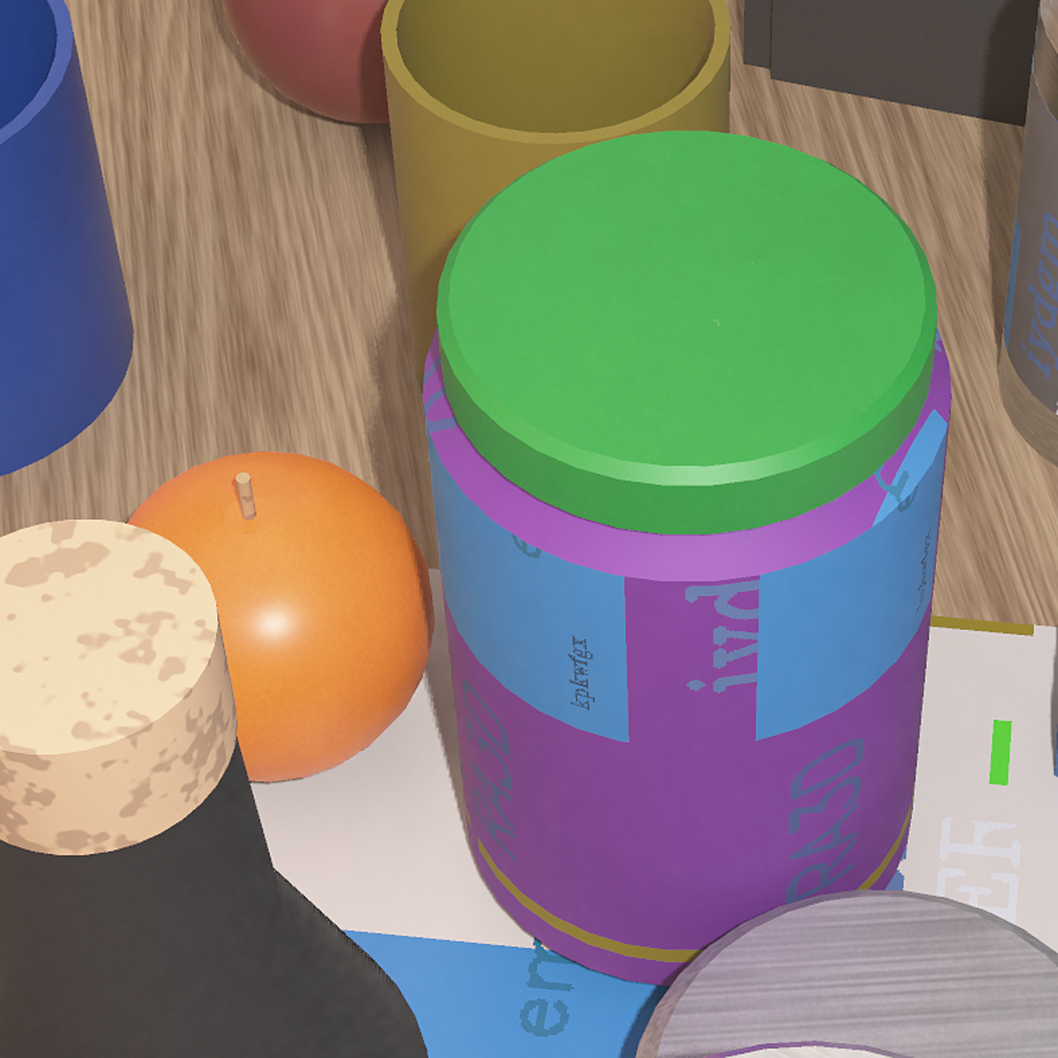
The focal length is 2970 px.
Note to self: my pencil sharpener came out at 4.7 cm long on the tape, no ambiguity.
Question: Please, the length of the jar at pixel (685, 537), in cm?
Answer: 13.8 cm

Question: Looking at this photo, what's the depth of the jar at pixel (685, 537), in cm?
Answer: 44.6 cm

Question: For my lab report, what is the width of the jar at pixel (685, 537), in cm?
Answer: 8.1 cm

